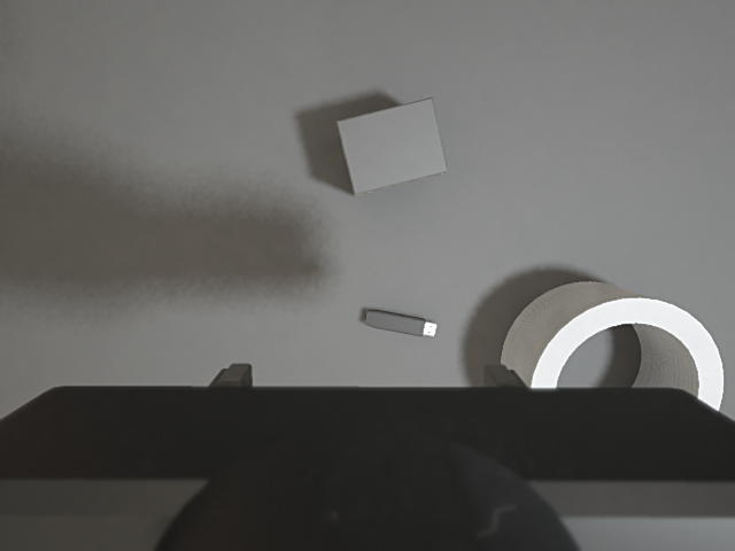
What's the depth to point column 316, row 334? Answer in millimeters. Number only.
273
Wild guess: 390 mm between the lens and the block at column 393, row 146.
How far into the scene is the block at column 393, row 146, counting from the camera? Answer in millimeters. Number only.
216
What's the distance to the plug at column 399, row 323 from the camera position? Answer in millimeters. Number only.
267
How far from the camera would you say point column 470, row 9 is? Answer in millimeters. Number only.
246
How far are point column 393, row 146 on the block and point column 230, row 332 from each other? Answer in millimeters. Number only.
147
